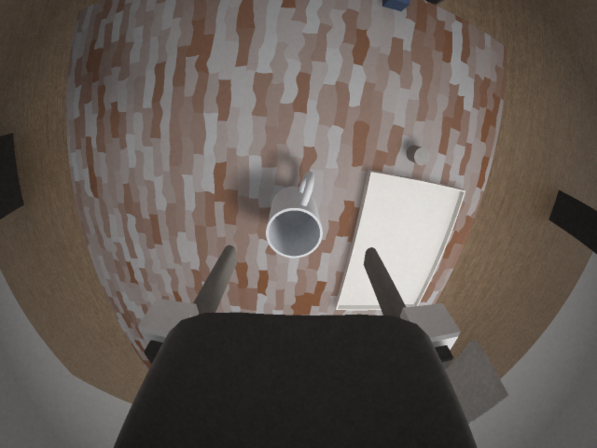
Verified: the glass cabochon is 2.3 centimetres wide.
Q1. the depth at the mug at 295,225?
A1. 37.8 centimetres

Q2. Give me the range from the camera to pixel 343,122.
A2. 31.3 centimetres

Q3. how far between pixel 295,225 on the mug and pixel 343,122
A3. 17.6 centimetres

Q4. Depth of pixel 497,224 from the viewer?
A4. 118.4 centimetres

